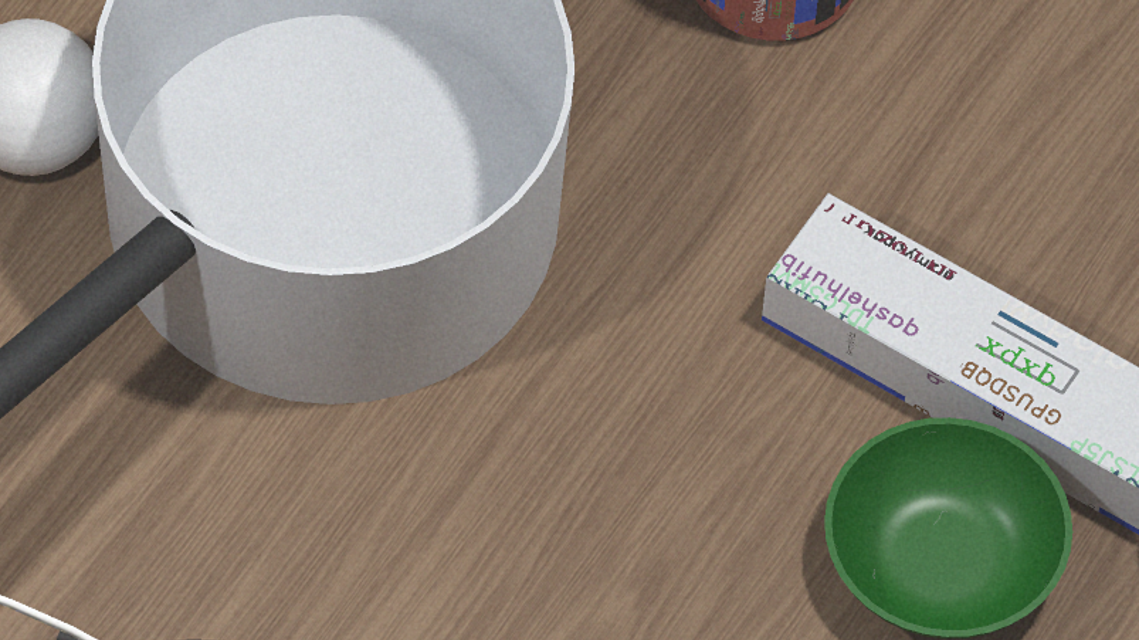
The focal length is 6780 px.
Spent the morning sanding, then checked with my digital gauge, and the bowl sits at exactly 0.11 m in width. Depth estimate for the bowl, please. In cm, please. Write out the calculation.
Actual size = 11.0 cm (your figure)
Opposite edges: (826, 527), (1071, 527)
Size in the image = 1071 − 826 = 245 px
Depth = focal length × actual size ÷ size in the image = 6780 × 11.0 ÷ 245 = 304.4 cm
